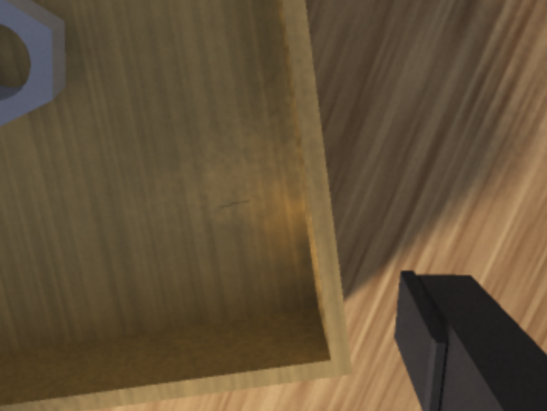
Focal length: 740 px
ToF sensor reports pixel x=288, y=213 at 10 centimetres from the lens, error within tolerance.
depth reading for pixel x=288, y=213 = 10 centimetres
